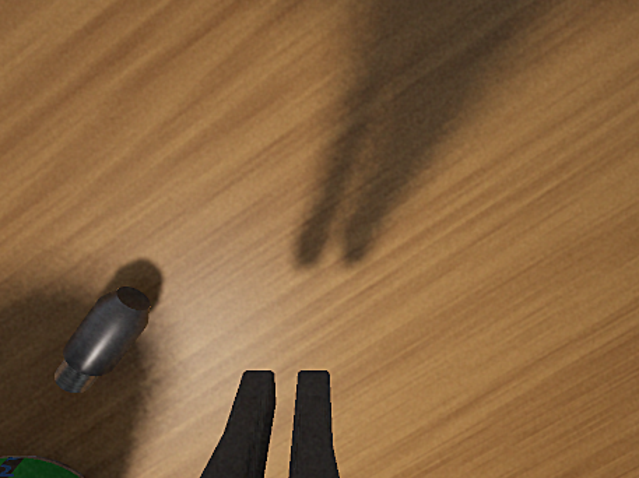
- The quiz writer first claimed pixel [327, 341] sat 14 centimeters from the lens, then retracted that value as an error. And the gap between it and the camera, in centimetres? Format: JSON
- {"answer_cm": 15.1}
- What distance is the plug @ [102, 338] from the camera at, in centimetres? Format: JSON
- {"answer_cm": 12.3}
